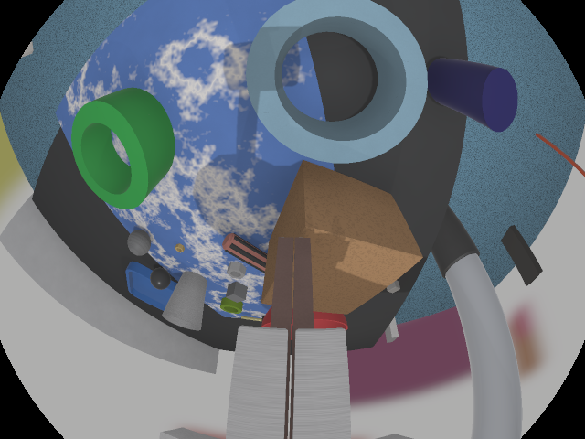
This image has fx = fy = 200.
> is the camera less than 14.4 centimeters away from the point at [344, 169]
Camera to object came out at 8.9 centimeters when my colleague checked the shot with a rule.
Yes.
